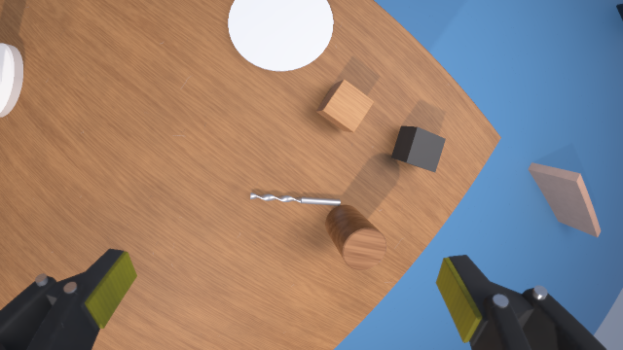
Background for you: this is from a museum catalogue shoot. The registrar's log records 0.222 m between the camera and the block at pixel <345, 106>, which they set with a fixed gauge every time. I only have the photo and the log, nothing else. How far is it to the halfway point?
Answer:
It works out to 0.111 m.
